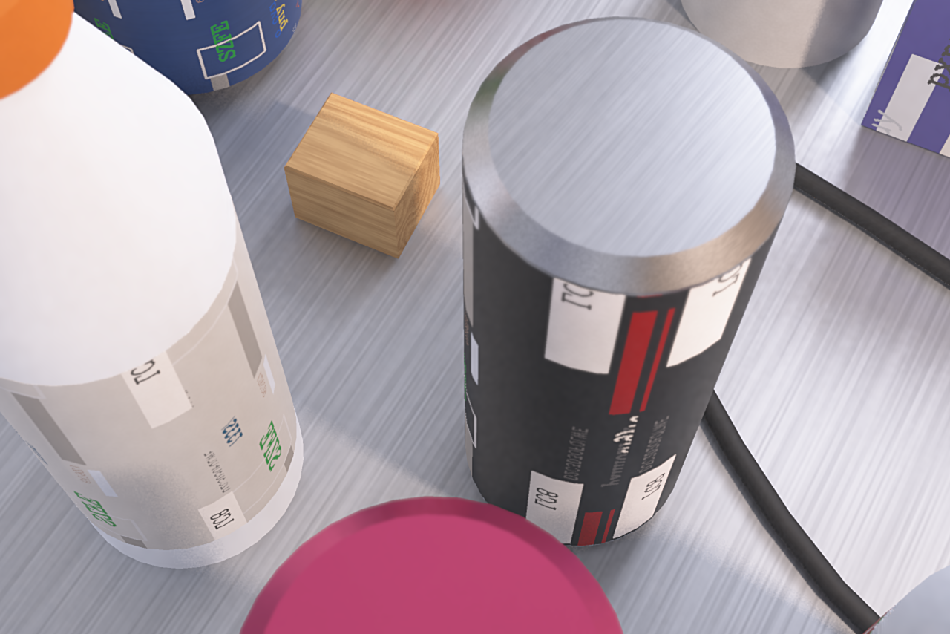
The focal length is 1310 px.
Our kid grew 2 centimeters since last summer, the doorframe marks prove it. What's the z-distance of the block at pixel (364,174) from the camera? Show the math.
Actual span: about 3.9 cm
Endpoints: (297, 147), (430, 201)
Span in the image = sqrt((430 - 297)^2 + (201 - 147)^2) = 144 px
Distance from the camera = focal length * actual span / span in the image = 1310 * 3.9 / 144 = 35.5 cm
